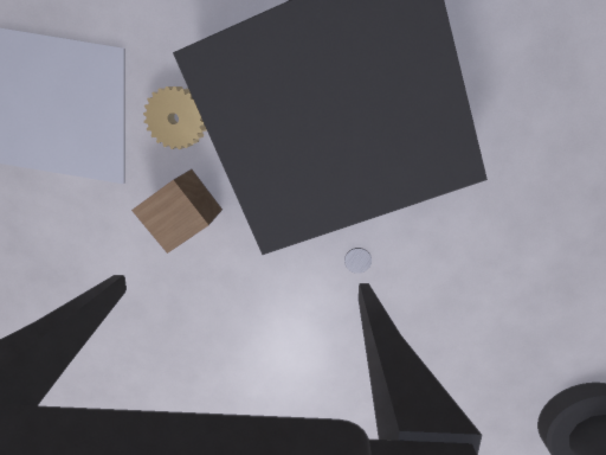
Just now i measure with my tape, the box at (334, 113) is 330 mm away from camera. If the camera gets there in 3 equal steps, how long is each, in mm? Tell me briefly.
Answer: That would be 110 mm.
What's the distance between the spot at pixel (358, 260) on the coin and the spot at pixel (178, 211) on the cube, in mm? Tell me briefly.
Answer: It comes to 201 mm.
